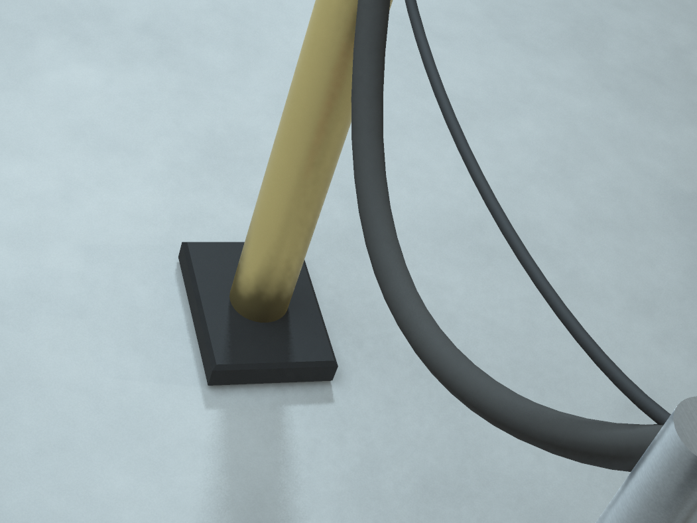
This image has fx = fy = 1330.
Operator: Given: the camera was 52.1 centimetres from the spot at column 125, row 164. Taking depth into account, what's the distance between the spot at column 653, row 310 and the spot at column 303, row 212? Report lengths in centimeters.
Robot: Approx. 18.2 centimetres.
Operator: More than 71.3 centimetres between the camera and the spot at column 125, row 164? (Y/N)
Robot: N.
